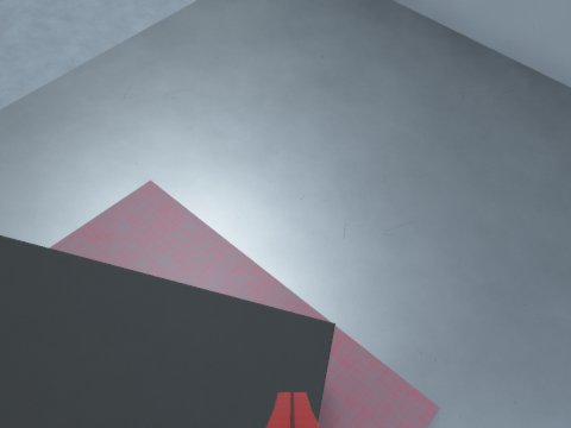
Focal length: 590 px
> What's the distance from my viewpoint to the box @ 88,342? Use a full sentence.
The camera depth at the box @ 88,342 is 11.9 inches.
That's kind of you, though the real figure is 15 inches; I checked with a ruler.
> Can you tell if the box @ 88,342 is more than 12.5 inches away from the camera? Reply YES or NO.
YES
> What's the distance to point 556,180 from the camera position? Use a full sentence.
Measured from the camera, point 556,180 is 25.7 inches away.
